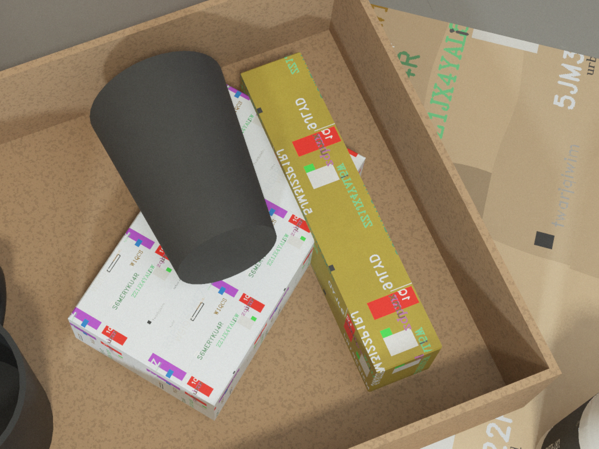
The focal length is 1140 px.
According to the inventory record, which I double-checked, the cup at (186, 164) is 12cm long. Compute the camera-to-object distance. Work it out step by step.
Actual size: about 12.0 cm (from the question)
Endpoints: (144, 60), (217, 281)
Size in the image = sqrt((217 - 144)^2 + (281 - 60)^2) = 233 px
Distance = focal length * actual size / size in the image = 1140 * 12.0 / 233 = 58.7 cm
